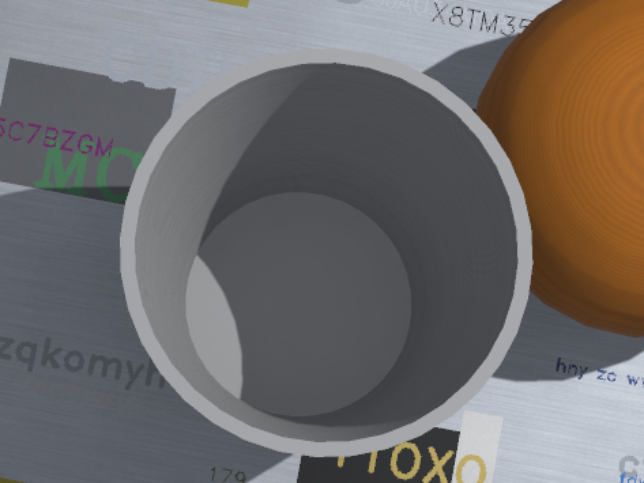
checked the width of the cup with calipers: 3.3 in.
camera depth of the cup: 28.8 in
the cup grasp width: 3.3 in
